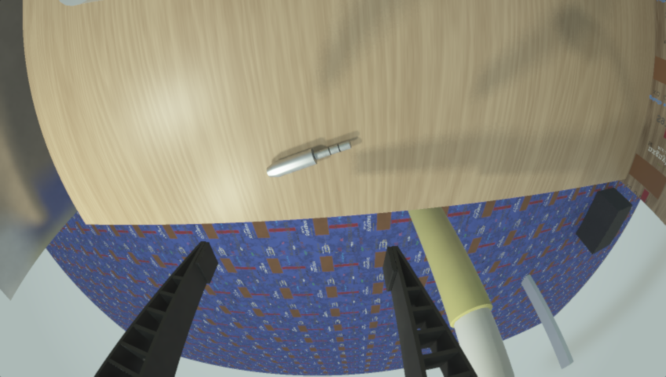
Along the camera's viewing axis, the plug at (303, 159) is 17.9 cm out.
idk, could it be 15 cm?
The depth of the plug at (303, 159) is 17.9 cm.
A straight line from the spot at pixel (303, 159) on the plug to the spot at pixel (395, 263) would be 10.6 cm long.
